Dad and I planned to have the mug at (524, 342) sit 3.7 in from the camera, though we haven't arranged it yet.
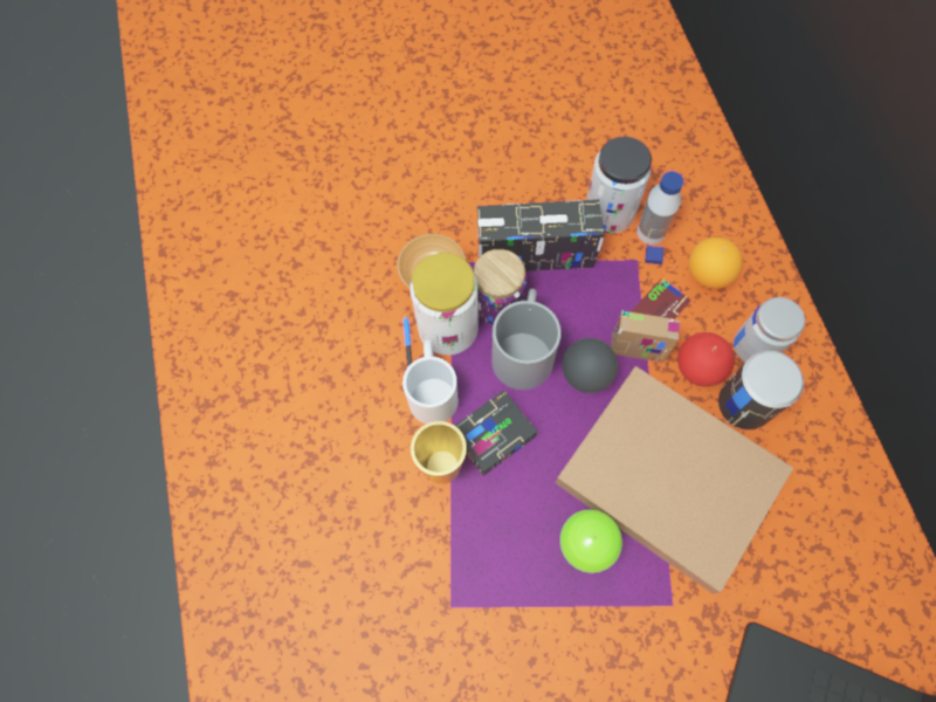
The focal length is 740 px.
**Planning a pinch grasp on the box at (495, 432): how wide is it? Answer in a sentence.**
Measured across, the box at (495, 432) comes to 3.6 in.

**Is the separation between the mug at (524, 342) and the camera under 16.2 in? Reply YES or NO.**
NO.

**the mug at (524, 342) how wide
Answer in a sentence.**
Edge to edge, the mug at (524, 342) spans 3.5 in.

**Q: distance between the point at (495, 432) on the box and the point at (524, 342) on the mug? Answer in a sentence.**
From the point at (495, 432) on the box to the point at (524, 342) on the mug it is 5.7 in.

